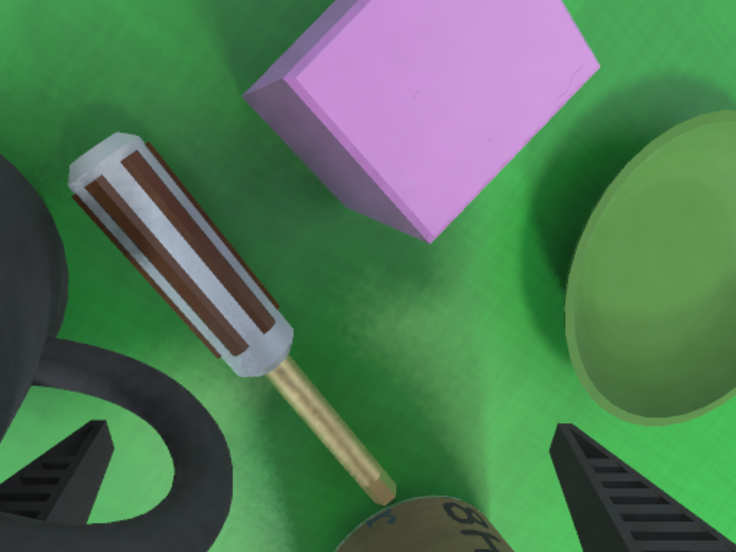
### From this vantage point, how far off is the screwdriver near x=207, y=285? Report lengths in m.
0.118 m

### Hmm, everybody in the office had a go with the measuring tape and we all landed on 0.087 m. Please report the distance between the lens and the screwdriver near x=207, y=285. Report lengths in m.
0.087 m

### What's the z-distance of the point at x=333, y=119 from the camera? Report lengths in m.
0.062 m

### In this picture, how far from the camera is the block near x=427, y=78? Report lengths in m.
0.065 m

